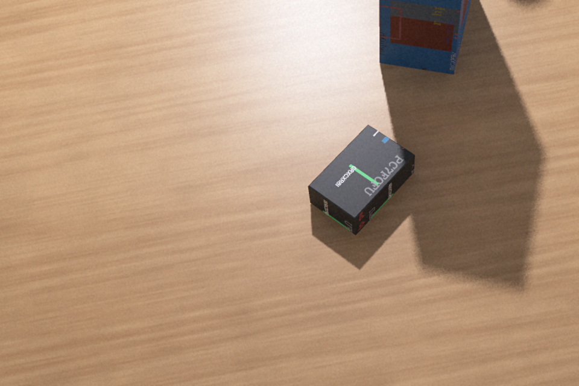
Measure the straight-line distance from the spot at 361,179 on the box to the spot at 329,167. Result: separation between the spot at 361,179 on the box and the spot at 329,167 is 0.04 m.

0.04 m.

